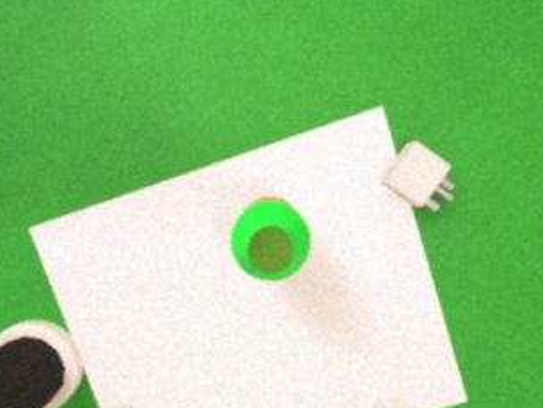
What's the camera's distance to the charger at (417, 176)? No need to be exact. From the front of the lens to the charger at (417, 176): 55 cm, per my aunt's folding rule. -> 55 cm
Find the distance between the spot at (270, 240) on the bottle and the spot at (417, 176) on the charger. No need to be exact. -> 21 cm
